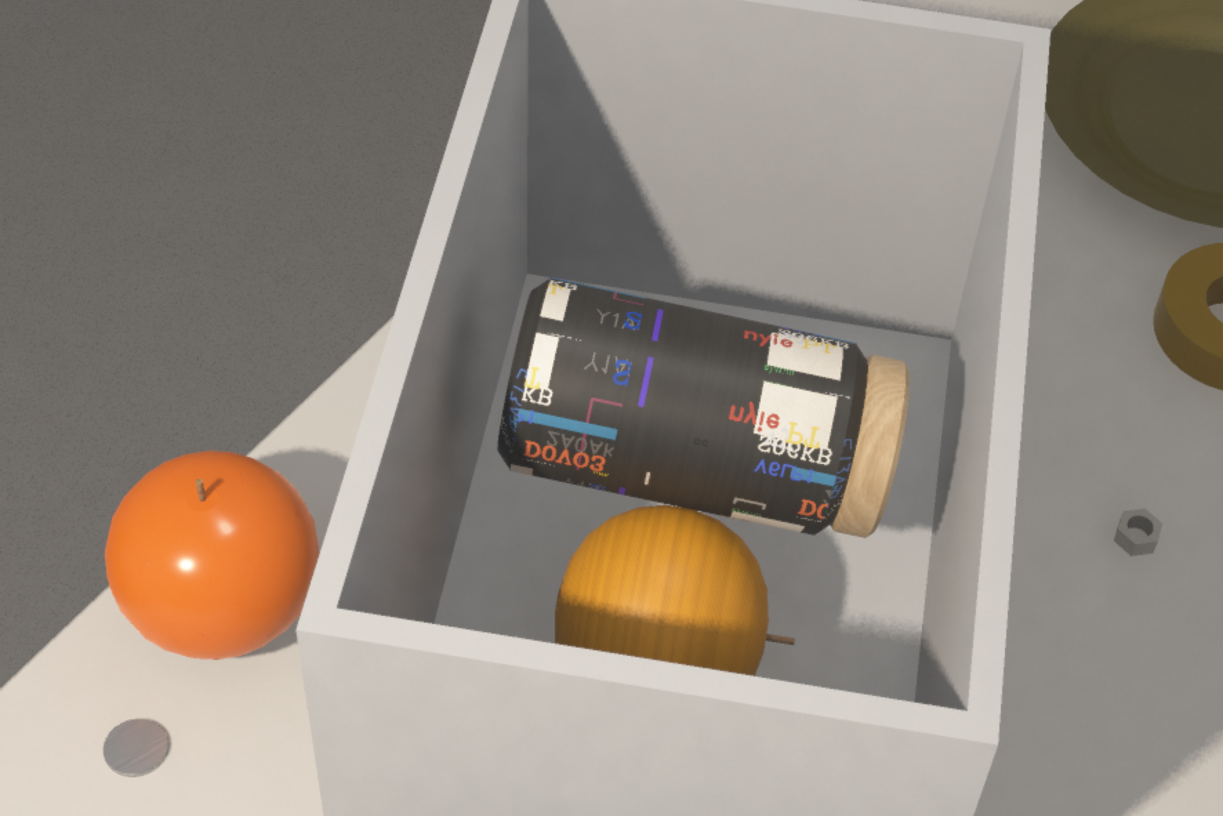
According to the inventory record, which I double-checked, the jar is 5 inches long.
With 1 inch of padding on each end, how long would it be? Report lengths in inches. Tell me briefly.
It works out to 7 inches.
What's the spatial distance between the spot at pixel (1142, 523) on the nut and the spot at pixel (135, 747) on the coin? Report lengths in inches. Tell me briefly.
It comes to 15 inches.
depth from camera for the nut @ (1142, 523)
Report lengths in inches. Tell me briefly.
The camera is 32 inches from the nut @ (1142, 523).
